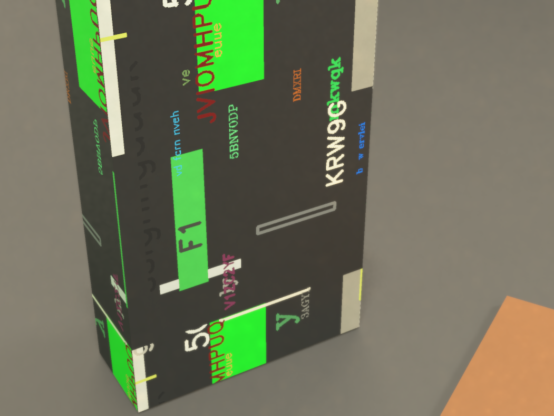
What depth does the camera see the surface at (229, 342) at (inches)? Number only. 13.9
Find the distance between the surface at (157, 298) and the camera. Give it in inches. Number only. 12.8
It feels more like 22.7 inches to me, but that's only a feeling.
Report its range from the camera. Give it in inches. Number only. 12.8
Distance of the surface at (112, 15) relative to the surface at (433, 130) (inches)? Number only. 11.3
